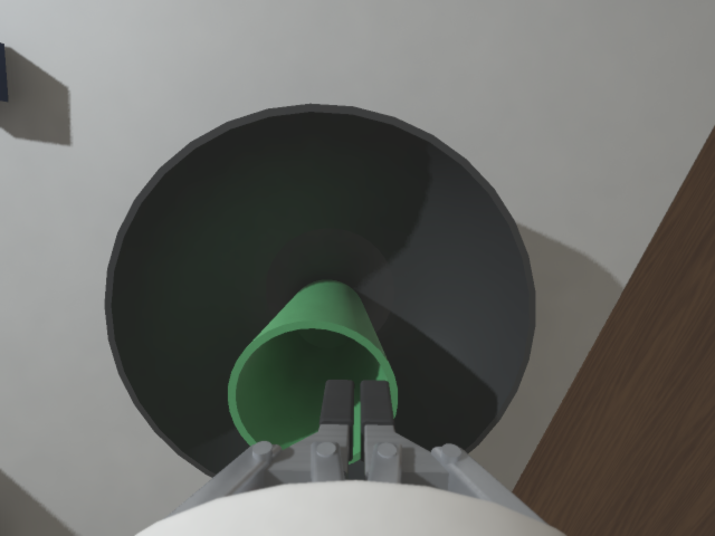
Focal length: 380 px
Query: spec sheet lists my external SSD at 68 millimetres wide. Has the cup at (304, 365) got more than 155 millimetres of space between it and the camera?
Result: Yes.
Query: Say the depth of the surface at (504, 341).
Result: 190 millimetres.
